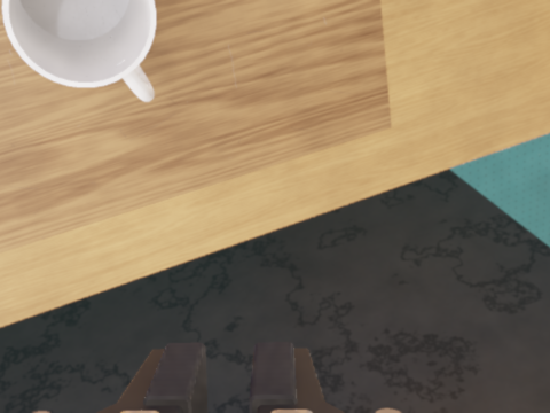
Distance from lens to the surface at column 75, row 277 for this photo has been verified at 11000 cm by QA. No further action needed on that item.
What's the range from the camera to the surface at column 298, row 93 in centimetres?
55 cm

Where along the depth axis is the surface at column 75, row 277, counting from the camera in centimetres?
Roughly 56.8 cm. The 11000 cm figure must have the wrong number or unit.

